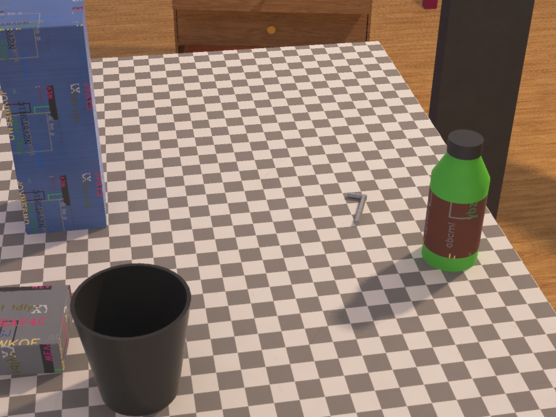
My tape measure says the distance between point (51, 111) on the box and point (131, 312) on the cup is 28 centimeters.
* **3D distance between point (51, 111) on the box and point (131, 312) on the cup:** 28 centimeters.
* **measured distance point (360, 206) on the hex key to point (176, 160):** 28.4 centimeters.
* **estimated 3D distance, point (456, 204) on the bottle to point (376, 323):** 16.6 centimeters.
